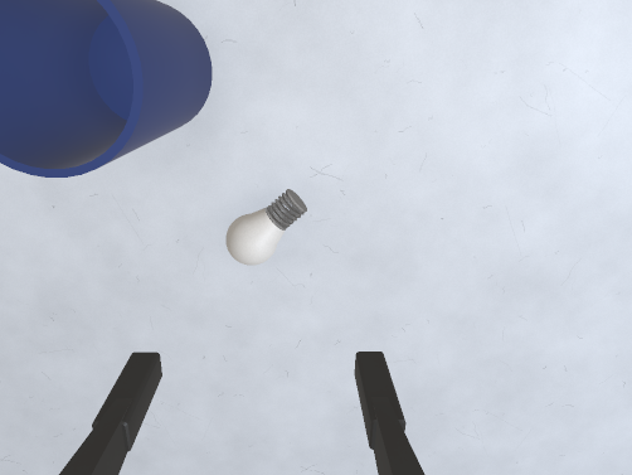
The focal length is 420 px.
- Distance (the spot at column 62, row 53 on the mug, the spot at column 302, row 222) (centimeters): 14.9
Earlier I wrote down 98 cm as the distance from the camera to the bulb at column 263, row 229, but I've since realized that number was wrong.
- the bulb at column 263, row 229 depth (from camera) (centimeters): 22.5
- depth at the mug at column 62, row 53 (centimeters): 18.5
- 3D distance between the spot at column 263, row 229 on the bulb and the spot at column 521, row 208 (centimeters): 15.2
